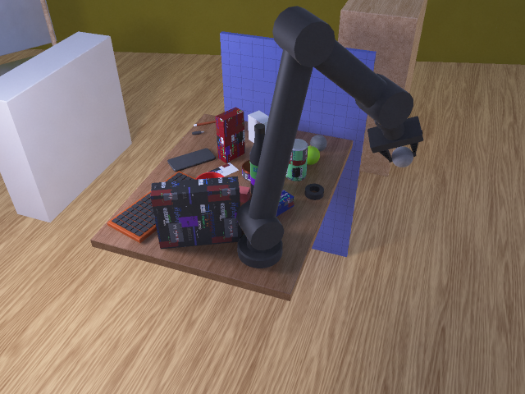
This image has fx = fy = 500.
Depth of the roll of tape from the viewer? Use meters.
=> 1.5
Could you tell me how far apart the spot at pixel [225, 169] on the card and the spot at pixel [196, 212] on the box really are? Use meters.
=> 0.37
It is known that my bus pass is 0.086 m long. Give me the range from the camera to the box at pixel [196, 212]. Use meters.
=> 1.29
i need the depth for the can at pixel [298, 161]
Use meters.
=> 1.53
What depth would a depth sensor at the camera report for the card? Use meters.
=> 1.63
